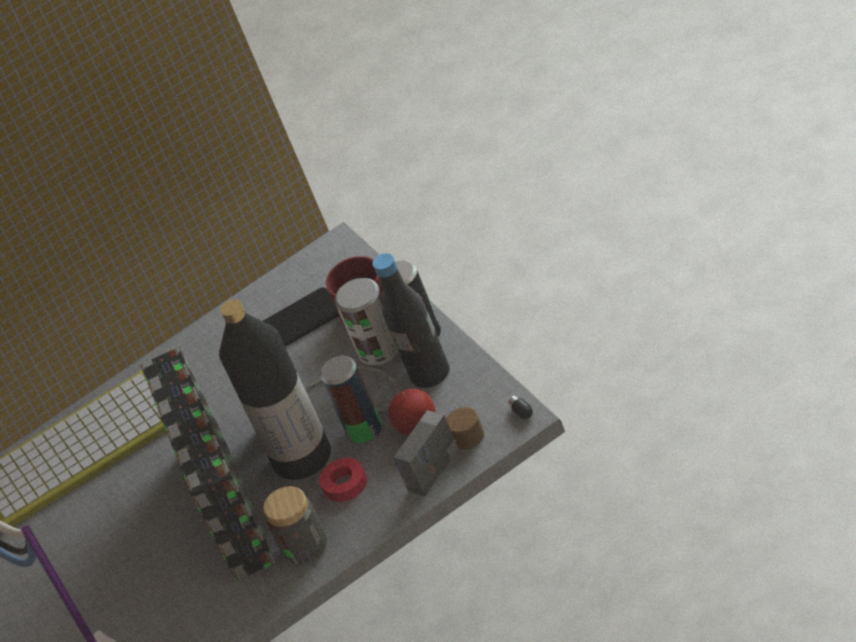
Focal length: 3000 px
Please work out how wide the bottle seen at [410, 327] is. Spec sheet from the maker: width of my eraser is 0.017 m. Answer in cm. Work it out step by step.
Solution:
Depth ≈ 419.8 cm
Endpoints: (388, 328), (427, 311)
Size in pixels = √((427 - 388)² + (328 - 311)²) = 43 px
Real size = depth × size in pixels / focal length = 419.8 × 43 / 3000 = 6.0 cm
